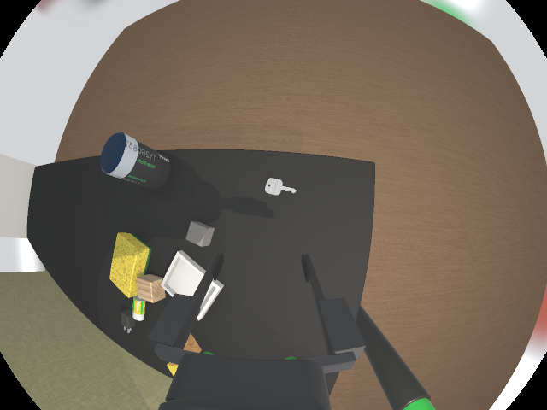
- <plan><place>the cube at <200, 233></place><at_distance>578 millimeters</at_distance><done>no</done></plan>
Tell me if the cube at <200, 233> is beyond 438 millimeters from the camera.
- no
